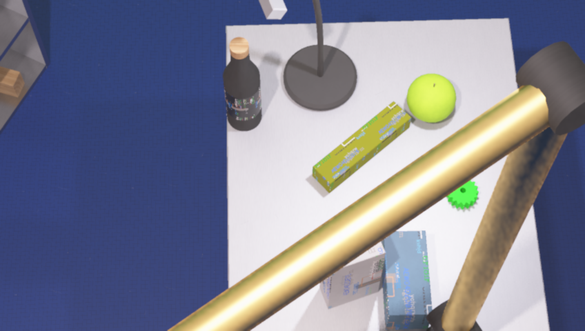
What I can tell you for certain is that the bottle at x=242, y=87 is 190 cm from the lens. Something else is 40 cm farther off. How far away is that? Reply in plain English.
It works out to 230 cm.
